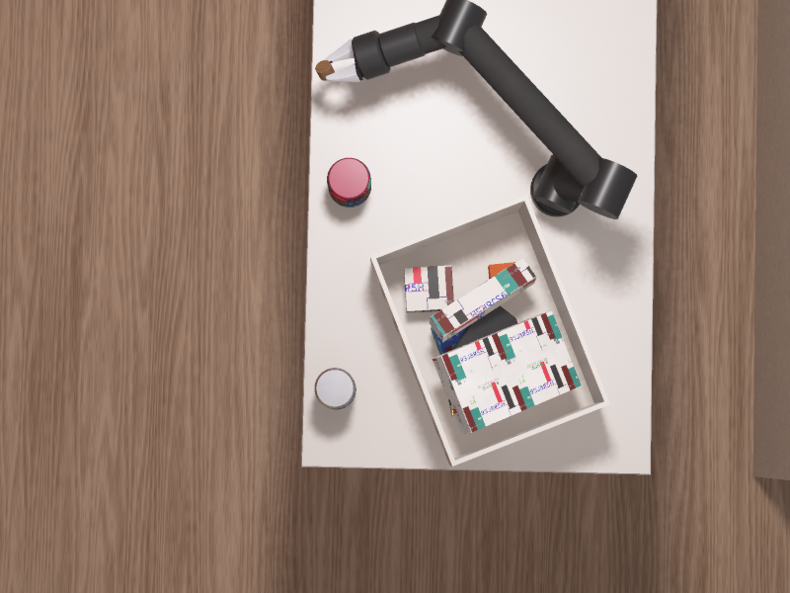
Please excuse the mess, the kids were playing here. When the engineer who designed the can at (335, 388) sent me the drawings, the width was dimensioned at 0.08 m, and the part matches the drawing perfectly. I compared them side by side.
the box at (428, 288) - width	0.09 m
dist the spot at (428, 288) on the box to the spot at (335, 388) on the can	0.27 m
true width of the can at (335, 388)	0.08 m
